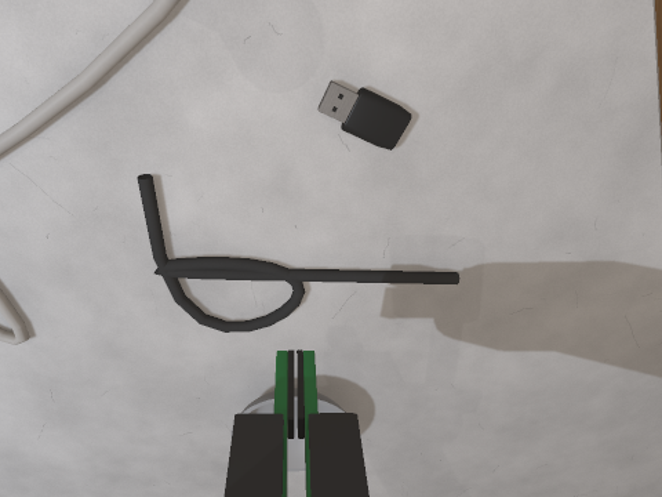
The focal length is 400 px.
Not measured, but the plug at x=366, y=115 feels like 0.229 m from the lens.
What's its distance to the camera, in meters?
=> 0.161 m
